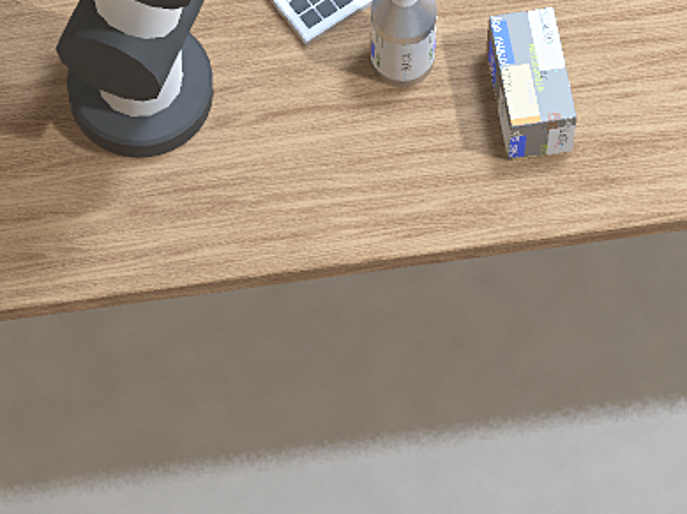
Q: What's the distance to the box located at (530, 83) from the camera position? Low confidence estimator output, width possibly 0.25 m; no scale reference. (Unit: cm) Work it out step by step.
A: Physical size ≈ 7.0 cm
Opposite edges: (496, 90), (567, 76)
Apparent size = √((567 - 496)² + (90 - 76)²) = 72 px
Focal length ≈ 3770 px
Distance = focal length × physical size / apparent size = 3770 × 7.0 / 72 = 366.5 cm
